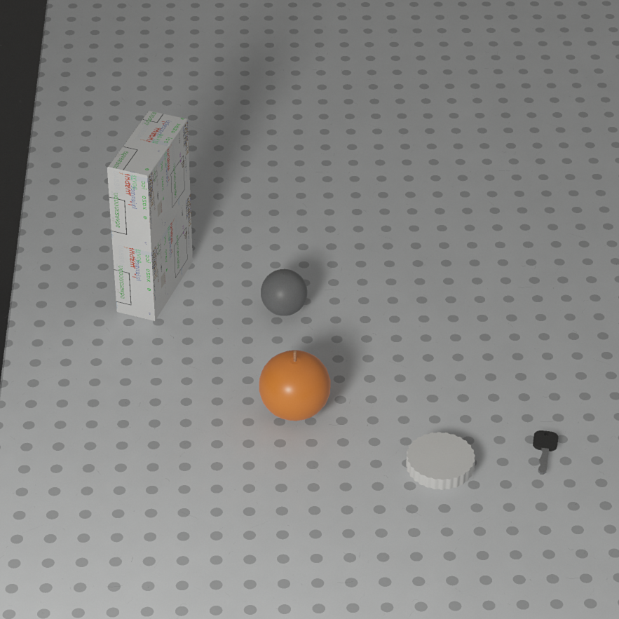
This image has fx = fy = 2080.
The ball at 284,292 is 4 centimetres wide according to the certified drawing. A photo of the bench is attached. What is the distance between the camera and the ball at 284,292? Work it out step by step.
Real span = 4.0 cm, as given
Opposite edges: (261, 292), (306, 292)
Span in pixels = 306 - 261 = 45 px
Distance from the camera = focal length * real span / span in pixels = 2080 * 4.0 / 45 = 184.9 cm
